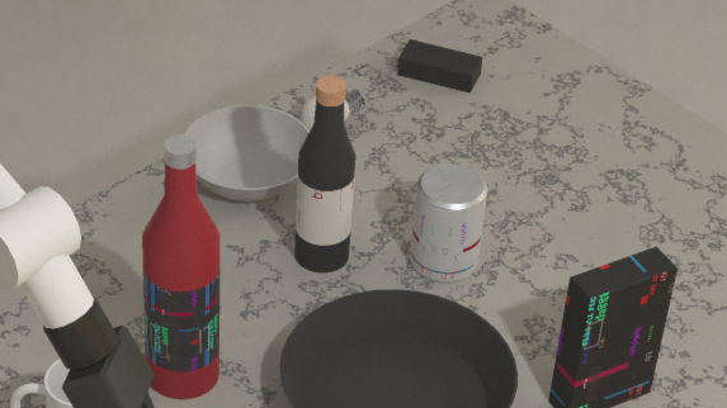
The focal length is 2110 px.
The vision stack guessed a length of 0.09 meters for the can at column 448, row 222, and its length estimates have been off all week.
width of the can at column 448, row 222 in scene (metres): 0.07
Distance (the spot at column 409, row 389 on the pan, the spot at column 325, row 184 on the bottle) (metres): 0.23
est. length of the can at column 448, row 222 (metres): 0.12
